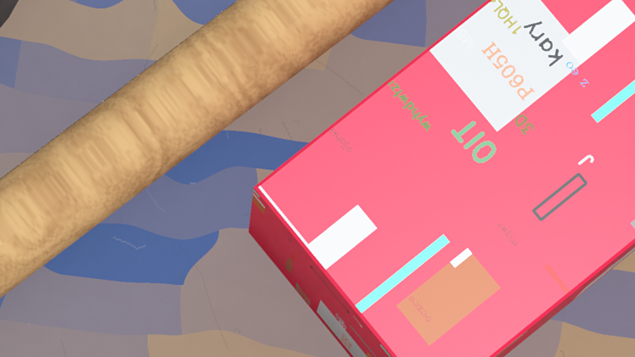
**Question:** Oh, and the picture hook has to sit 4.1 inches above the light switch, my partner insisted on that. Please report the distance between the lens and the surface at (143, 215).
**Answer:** about 34.3 inches

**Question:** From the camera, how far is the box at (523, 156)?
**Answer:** about 31.3 inches

